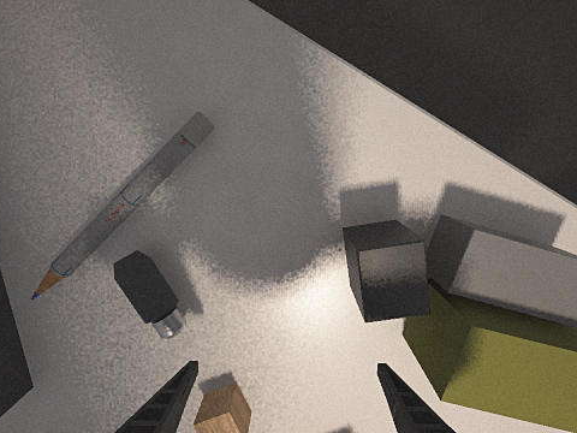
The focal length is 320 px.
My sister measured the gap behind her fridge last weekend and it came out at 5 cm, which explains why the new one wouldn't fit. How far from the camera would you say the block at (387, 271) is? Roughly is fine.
13 cm
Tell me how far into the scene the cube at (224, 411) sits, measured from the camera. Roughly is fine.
17 cm
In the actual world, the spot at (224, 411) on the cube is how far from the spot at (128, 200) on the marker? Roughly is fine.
12 cm
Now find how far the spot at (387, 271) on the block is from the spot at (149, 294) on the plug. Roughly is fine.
12 cm
